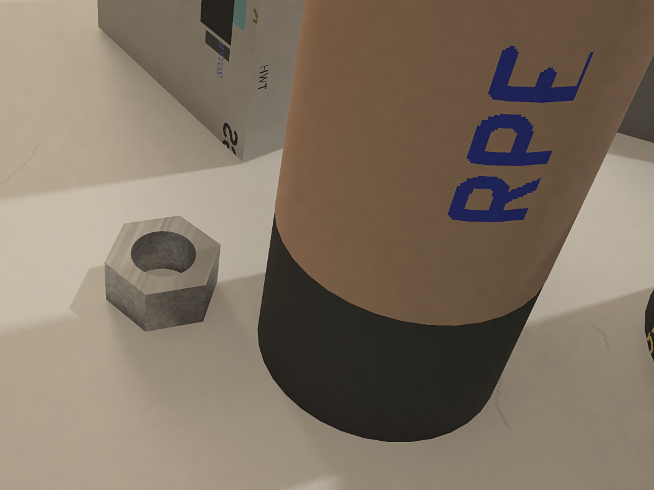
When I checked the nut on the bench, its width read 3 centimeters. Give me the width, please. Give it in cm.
3

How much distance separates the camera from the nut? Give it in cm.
24

